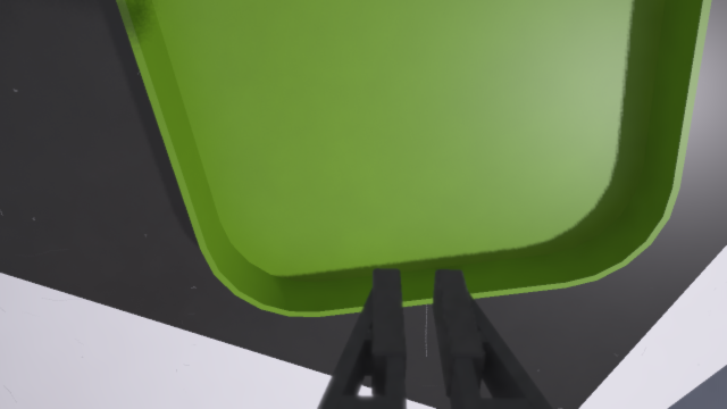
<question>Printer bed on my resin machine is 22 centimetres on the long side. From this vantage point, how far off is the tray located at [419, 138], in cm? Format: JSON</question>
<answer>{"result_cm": 26.7}</answer>
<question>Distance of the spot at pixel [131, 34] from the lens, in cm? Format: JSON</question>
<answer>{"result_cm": 21.3}</answer>
